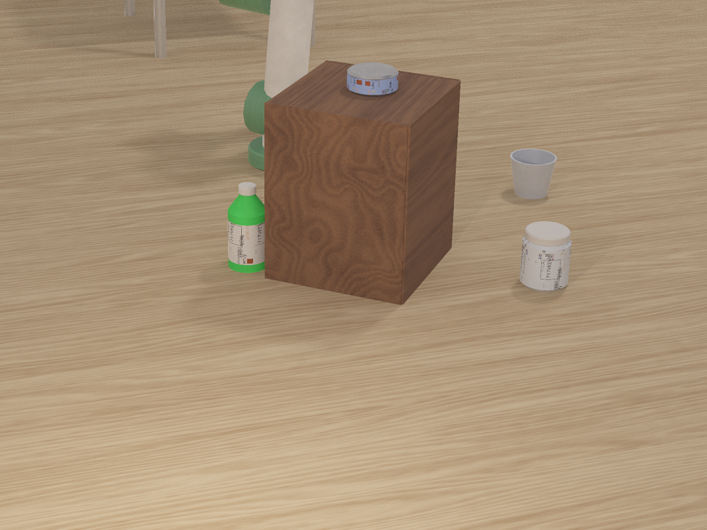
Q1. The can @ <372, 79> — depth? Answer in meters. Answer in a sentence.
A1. The can @ <372, 79> sits about 2.47 metres away.

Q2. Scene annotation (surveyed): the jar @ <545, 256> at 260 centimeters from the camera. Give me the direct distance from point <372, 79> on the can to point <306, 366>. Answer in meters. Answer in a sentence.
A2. I get 0.52 metres.

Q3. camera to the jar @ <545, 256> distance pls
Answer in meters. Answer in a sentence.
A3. It's 2.6 metres, as stated.

